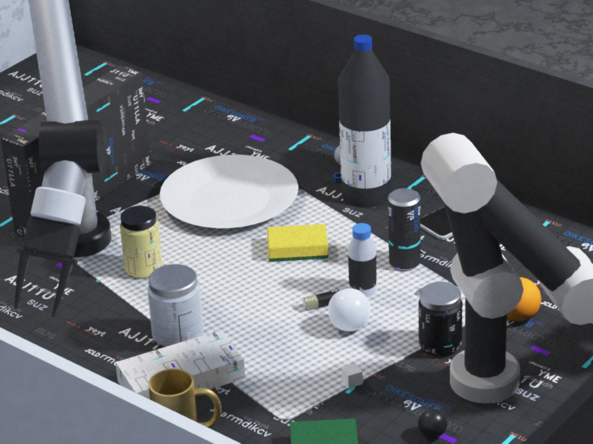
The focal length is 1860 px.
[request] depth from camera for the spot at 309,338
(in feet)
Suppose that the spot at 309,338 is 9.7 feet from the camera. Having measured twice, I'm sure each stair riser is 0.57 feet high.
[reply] 9.7 feet
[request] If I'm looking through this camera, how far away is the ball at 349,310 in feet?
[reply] 9.6 feet
